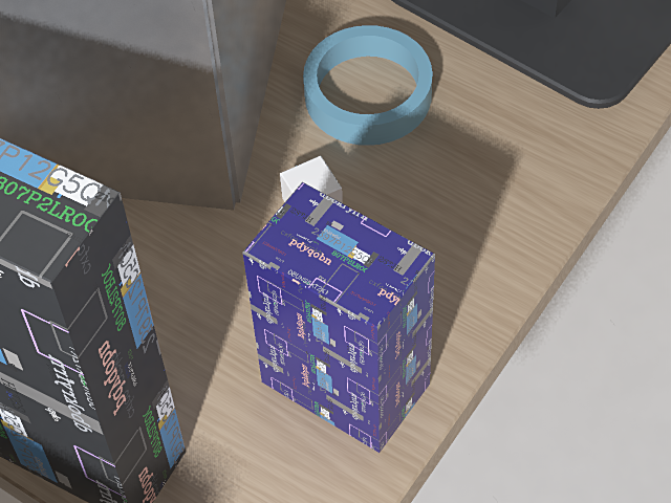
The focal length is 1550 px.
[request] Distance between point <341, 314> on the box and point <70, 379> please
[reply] It comes to 16 cm.
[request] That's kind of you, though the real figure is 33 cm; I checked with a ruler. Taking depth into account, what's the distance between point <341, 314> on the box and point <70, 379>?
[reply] 33 cm, going by the figure you gave.
